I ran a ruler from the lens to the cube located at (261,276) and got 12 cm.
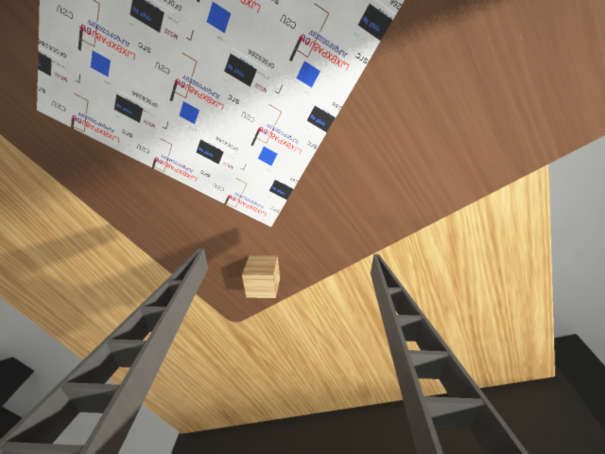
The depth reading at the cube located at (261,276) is 12 cm.
